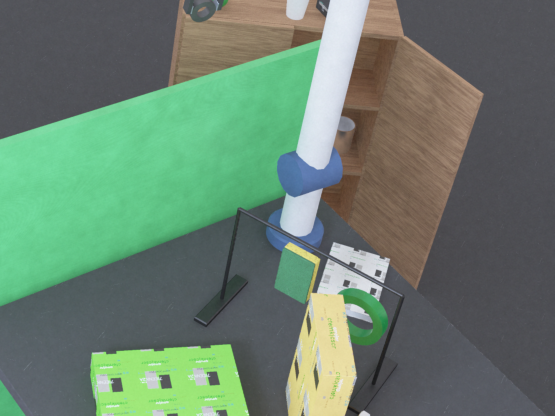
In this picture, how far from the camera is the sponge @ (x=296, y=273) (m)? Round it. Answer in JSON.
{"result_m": 2.4}
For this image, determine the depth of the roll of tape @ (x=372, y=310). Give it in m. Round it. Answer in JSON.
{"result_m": 2.3}
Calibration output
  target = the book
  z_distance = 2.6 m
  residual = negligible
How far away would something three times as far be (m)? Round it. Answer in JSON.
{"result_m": 7.8}
